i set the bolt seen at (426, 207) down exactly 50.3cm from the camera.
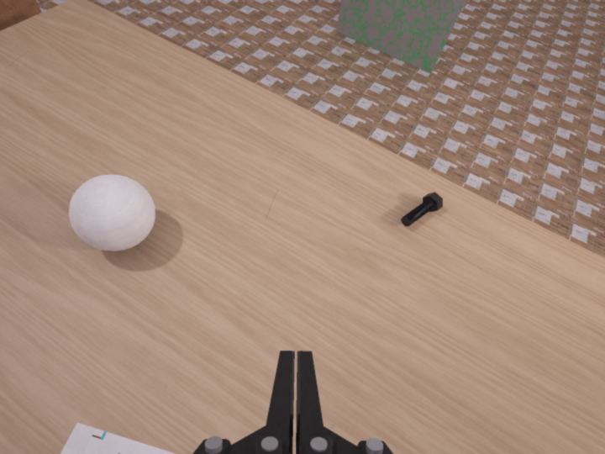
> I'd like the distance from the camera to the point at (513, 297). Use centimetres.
The camera is 46.4cm from the point at (513, 297).
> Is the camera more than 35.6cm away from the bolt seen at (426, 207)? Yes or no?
Yes.
